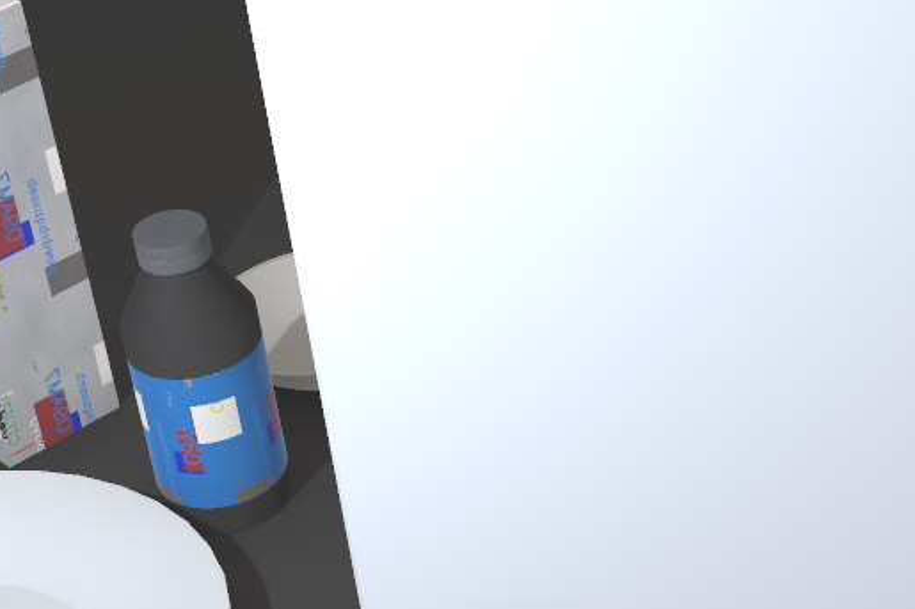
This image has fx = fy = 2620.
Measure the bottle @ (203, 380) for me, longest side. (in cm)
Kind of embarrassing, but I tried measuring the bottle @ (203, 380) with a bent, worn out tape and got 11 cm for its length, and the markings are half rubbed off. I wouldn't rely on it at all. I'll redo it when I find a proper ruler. 14.5
